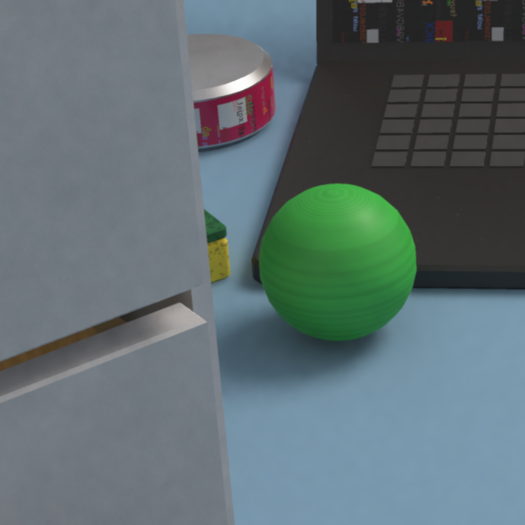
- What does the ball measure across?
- 65 mm
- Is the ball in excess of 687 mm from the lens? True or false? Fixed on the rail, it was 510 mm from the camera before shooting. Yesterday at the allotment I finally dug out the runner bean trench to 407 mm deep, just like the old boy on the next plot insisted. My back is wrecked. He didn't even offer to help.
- False
